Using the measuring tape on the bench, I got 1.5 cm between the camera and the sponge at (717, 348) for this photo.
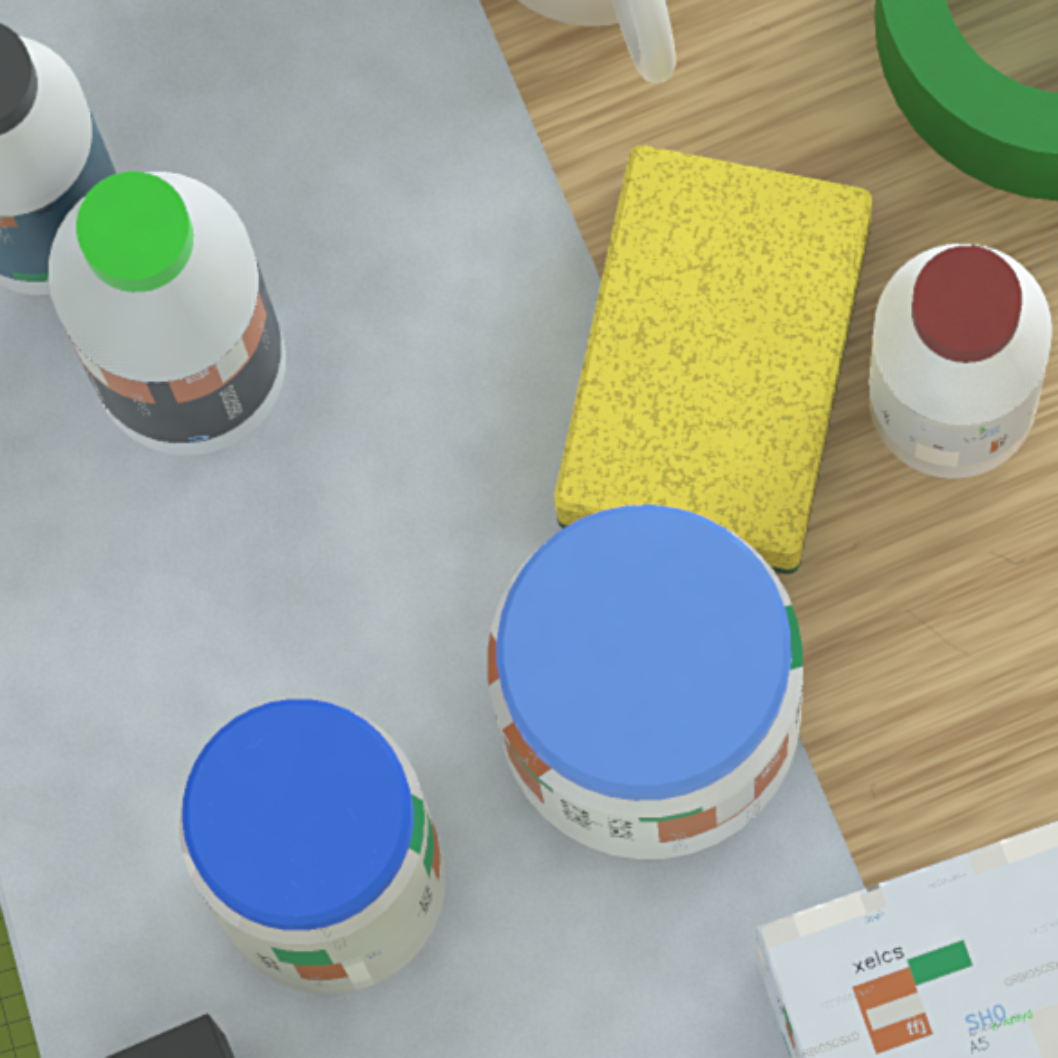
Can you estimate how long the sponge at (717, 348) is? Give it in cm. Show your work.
1.5 cm can't be right, so I'll go by the picture.
Distance from the camera ≈ 152.2 cm
Endpoints: (681, 508), (752, 166)
Size in the image = √((752 − 681)² + (508 − 166)²) = 349 px
Focal length ≈ 5310 px
Real size = distance from the camera × size in the image / focal length = 152.2 × 349 / 5310 = 10.0 cm
